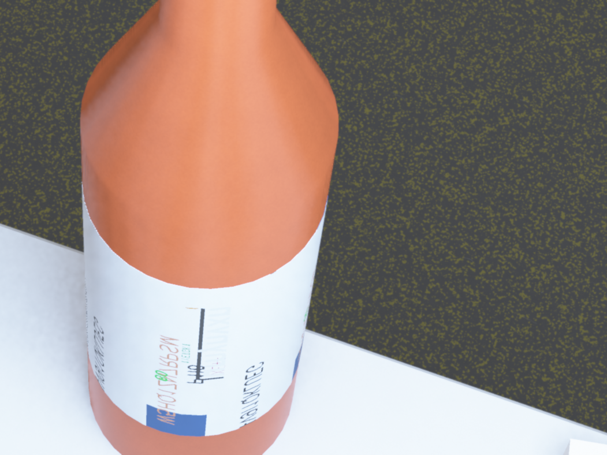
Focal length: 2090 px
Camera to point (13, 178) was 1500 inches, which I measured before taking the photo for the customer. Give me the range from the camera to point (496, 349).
65 inches
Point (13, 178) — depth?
It looks closer to 66.7 inches, so I'd double-check that 1500 inches.
